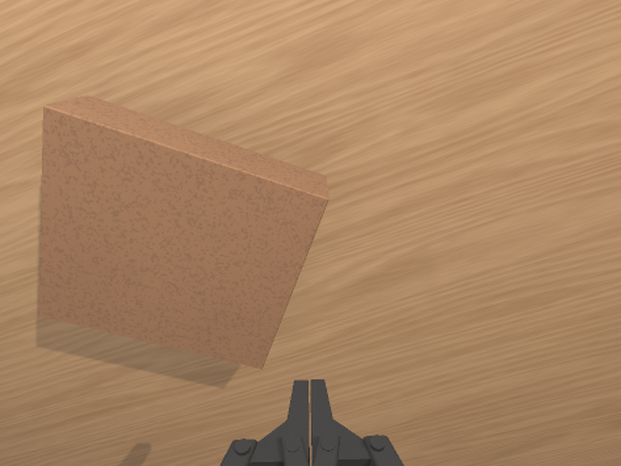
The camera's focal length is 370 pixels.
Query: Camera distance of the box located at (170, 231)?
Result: 23.6 cm
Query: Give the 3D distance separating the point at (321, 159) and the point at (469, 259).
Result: 14.6 cm
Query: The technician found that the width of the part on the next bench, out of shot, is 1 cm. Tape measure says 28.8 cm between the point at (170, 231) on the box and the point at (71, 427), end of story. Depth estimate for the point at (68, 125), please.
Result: 20 cm
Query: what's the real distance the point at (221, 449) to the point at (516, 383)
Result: 30.6 cm
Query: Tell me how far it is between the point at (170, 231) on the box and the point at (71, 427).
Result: 28.8 cm
